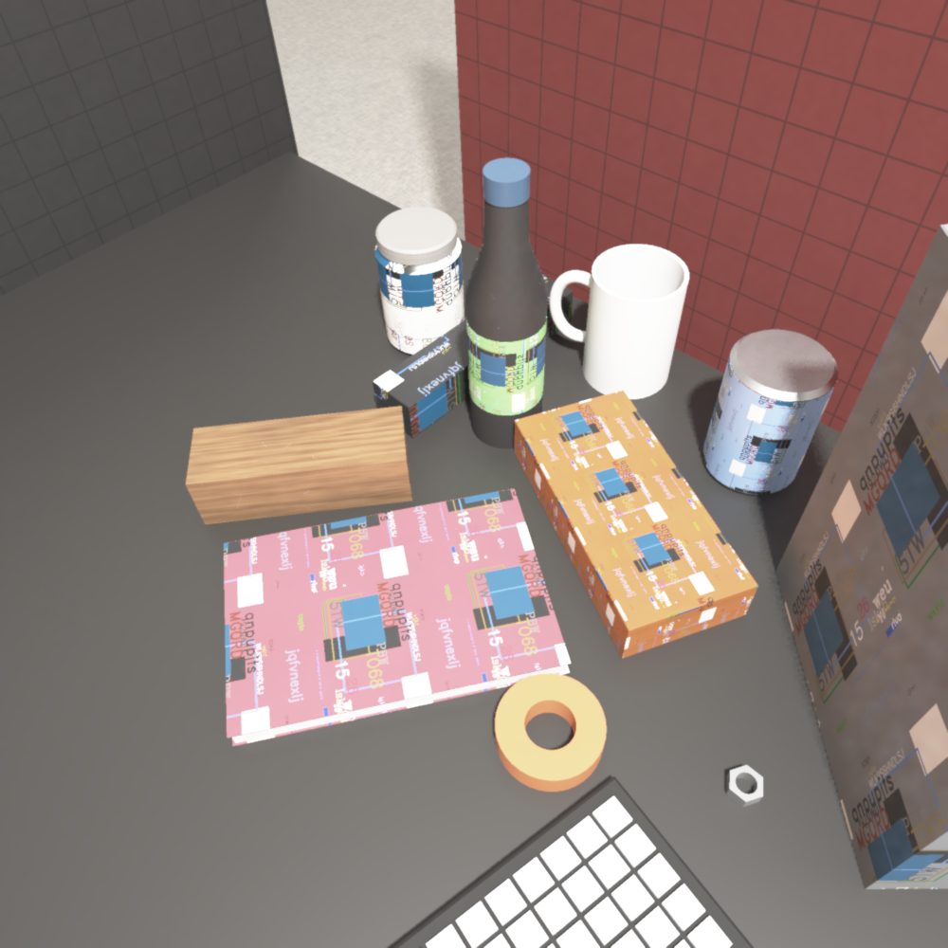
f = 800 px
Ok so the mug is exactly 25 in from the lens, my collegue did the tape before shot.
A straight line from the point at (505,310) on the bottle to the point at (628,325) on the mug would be 5 in long.
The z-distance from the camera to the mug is 25 in.
